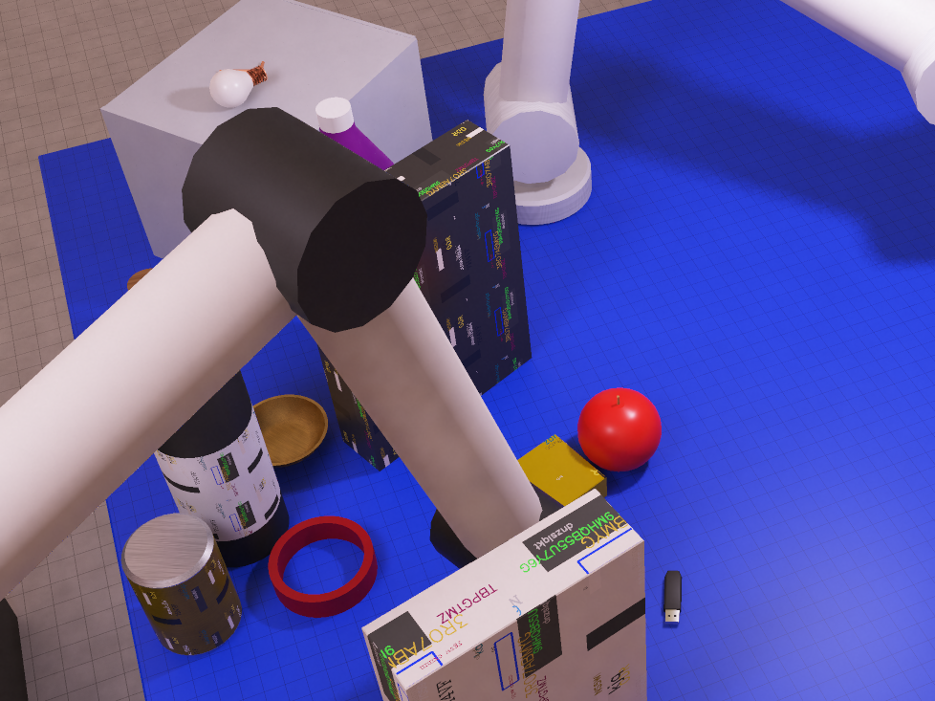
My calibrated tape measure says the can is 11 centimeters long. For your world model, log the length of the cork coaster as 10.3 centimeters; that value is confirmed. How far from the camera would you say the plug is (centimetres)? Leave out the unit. 103.6
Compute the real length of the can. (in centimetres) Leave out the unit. 11
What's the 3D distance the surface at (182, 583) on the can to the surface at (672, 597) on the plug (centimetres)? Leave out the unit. 35.9
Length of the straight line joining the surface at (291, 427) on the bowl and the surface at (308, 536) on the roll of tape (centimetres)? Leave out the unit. 12.4
